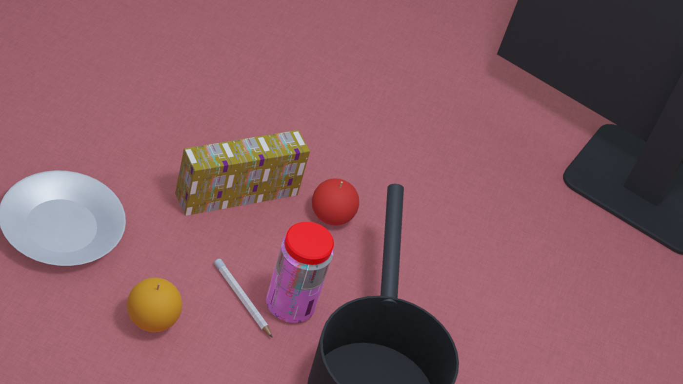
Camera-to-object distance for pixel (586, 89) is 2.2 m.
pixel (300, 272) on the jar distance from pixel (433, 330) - 0.2 m
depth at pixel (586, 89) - 2.2 m
